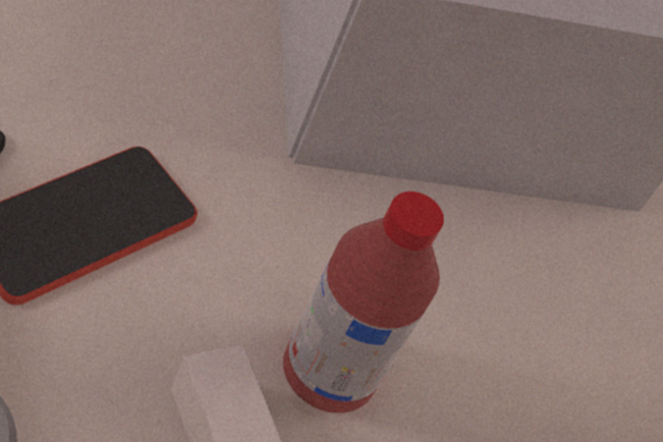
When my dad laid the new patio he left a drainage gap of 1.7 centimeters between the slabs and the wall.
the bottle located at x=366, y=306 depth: 71 centimeters
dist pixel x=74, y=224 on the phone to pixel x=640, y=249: 41 centimeters
